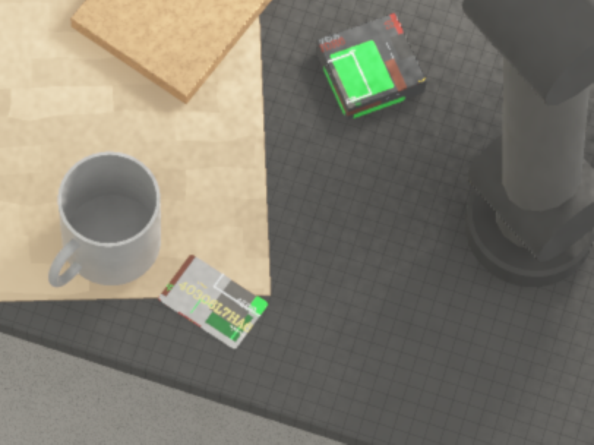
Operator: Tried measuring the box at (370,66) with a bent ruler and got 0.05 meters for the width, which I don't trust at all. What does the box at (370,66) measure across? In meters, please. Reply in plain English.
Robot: The width across the box at (370,66) works out to 0.08 meters.
